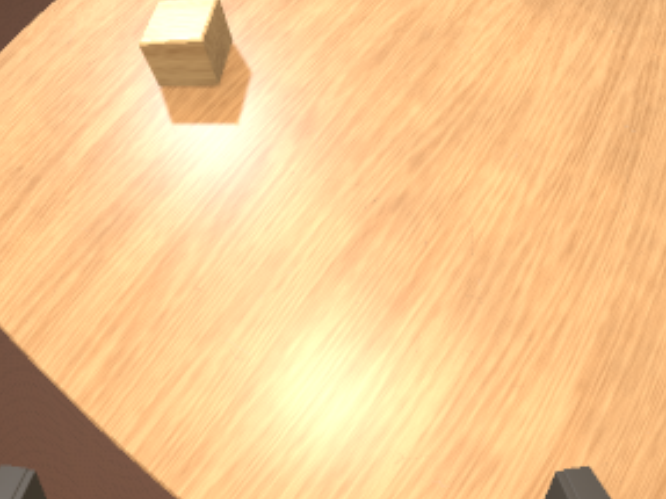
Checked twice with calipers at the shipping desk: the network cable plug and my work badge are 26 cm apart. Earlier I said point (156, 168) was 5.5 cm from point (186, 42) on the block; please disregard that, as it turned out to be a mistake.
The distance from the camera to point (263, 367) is 24.8 cm.
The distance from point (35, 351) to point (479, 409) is 22.6 cm.
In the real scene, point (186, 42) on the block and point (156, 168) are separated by 7.5 cm, point to point.
